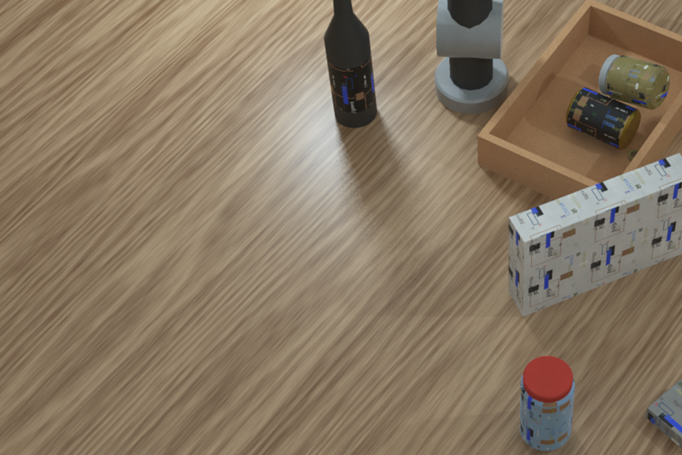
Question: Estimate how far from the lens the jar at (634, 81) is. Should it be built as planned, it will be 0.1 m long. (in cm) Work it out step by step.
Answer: Physical size ≈ 11.7 cm
Edges: (601, 71), (668, 91)
Size in pixels = √((668 − 601)² + (91 − 71)²) = 70 px
Focal length ≈ 1430 px
Depth = focal length × physical size ÷ size in pixels = 1430 × 11.7 ÷ 70 = 239.0 cm
